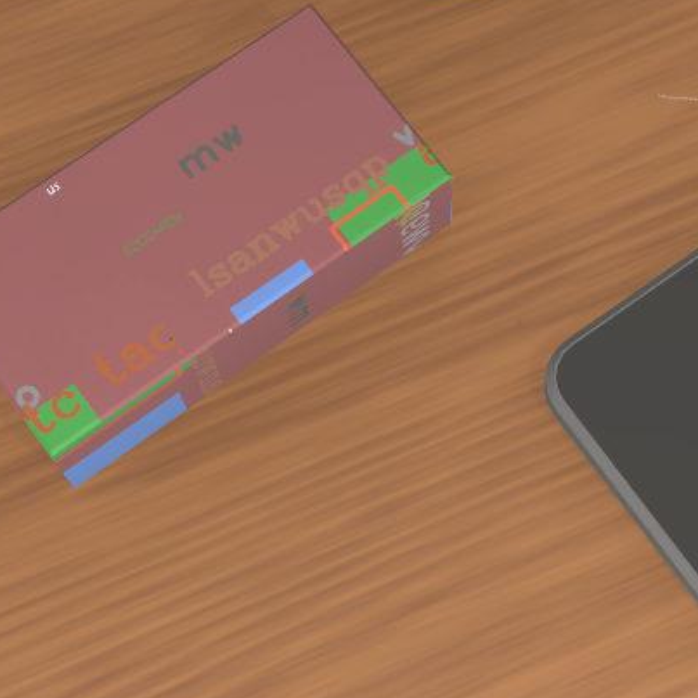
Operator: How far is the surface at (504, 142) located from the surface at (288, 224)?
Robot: ~57 mm.
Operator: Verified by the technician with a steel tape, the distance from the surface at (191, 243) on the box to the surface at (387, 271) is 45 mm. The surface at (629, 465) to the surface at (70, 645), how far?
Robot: ~113 mm.
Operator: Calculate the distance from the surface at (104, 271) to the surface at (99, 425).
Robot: ~30 mm.
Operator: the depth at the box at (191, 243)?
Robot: ~363 mm.
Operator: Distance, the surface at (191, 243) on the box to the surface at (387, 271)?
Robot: 45 mm.
